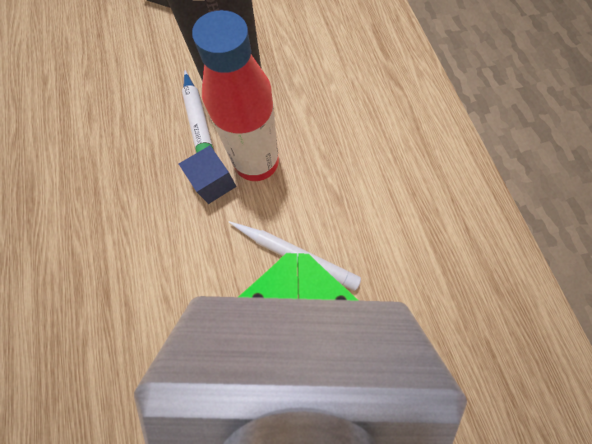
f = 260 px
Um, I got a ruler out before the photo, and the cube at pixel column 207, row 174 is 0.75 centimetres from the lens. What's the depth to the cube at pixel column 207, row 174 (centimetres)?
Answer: About 23.6 centimetres, going by the photo. Is 0.75 centimetres a typo?
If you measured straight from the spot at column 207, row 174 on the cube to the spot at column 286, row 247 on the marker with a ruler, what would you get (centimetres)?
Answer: approx. 9.9 centimetres
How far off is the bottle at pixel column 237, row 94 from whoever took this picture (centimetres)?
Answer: approx. 16.2 centimetres
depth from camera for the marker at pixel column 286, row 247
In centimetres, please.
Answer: approx. 23.9 centimetres
